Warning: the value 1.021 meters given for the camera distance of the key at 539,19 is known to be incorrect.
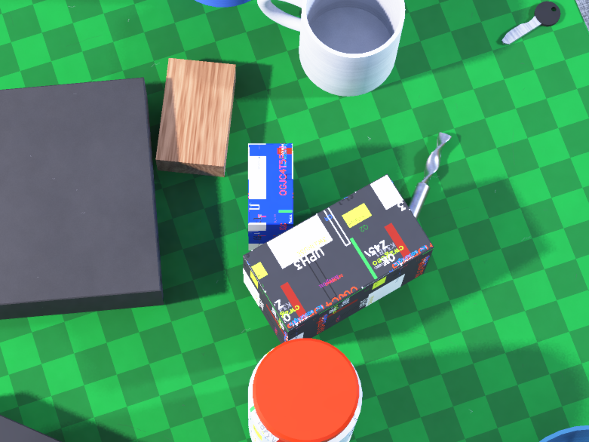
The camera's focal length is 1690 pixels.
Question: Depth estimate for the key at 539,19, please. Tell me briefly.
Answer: The key at 539,19 has a depth from the camera of 1.322 meters.

